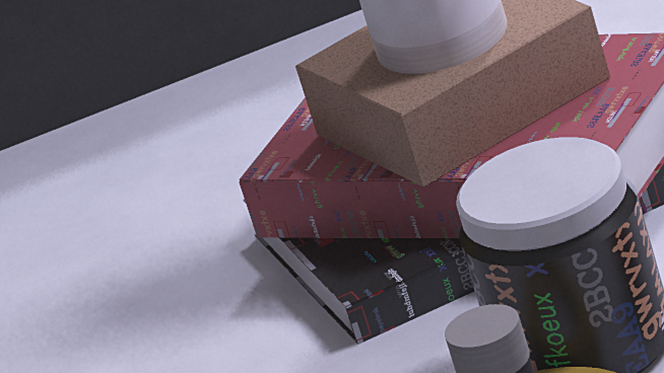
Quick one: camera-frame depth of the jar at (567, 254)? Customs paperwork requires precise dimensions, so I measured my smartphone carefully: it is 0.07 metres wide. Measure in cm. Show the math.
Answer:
True size ≈ 8.5 cm
Edge pixels: (474, 290), (650, 241)
Size in pixels = √((650 - 474)² + (290 - 241)²) = 183 px
Focal length ≈ 4680 px
Depth = focal length × true size / size in pixels = 4680 × 8.5 / 183 = 217.4 cm
